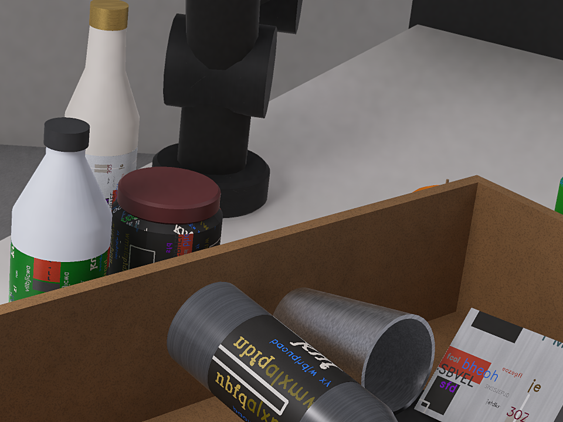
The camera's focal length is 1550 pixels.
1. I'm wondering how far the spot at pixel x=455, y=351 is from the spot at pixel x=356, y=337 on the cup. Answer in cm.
about 8 cm
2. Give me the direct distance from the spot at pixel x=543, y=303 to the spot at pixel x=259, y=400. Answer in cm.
about 39 cm
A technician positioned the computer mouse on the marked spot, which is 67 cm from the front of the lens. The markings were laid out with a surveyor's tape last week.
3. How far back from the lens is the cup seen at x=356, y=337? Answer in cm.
about 102 cm
